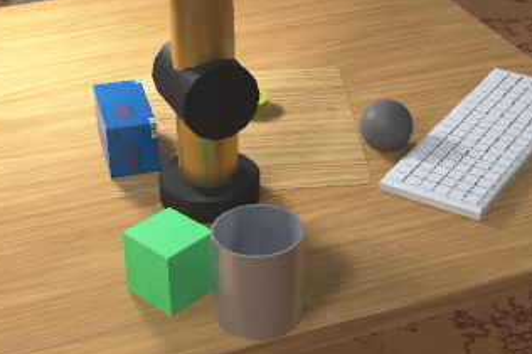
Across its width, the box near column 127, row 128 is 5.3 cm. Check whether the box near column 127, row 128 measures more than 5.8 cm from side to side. No.
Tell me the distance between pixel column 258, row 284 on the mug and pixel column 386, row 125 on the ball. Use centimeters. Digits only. 28.6
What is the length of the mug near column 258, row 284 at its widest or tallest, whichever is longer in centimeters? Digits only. 10.3
